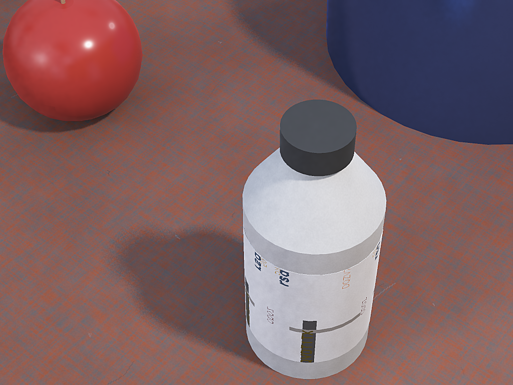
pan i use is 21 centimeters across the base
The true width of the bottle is 6 centimeters.
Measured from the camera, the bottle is 38 centimeters away.
